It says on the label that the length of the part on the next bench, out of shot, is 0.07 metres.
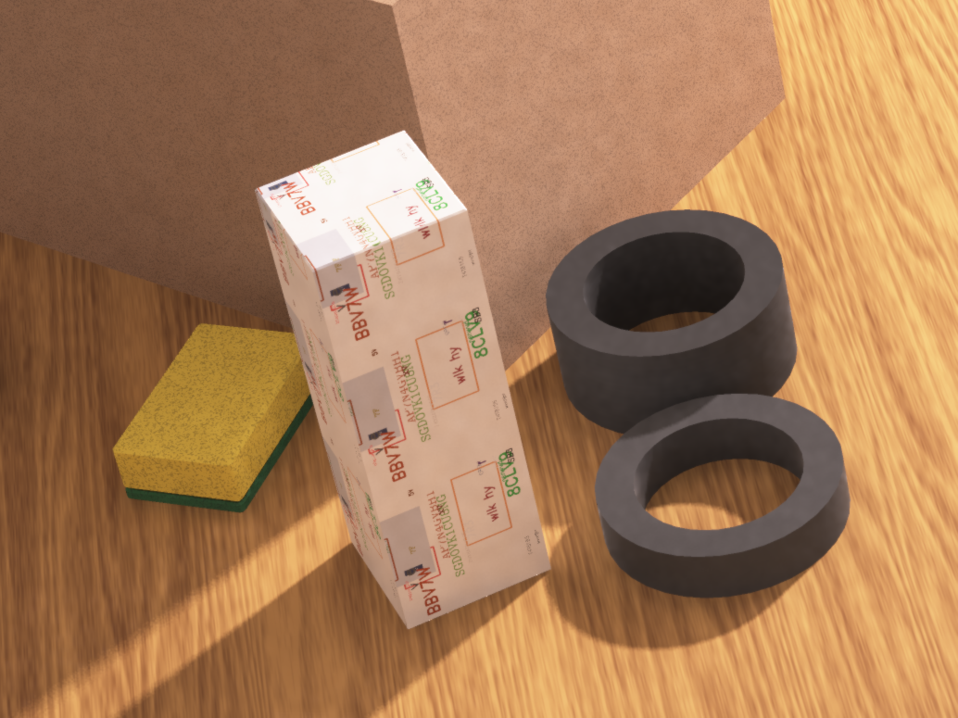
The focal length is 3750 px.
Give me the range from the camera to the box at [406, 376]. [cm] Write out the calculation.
Real span ~ 21.2 cm
Edges: (348, 153), (471, 603)
Span in pixels = sqrt((471 - 348)**2 + (603 - 153)**2) = 467 px
Depth = focal length * real span / span in pixels = 3750 * 21.2 / 467 = 170.2 cm
